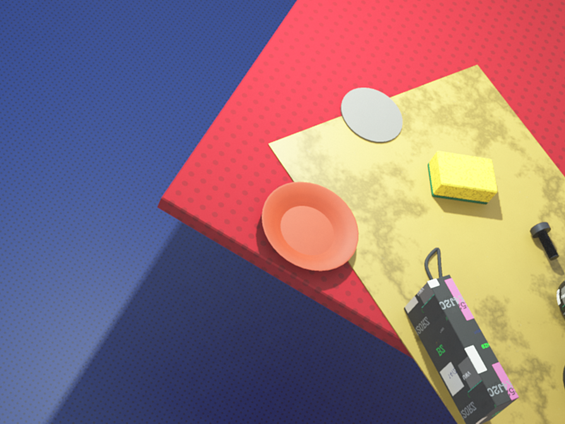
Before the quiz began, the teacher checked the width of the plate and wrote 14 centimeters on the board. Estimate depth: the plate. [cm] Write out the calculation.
Actual size ≈ 14.0 cm (from the question)
Opposite edges: (274, 190), (345, 261)
Size in the image = √((345 - 274)² + (261 - 190)²) = 100 px
Focal length ≈ 1100 px
Distance = focal length · actual size / size in the image = 1100 · 14.0 / 100 = 154.0 cm
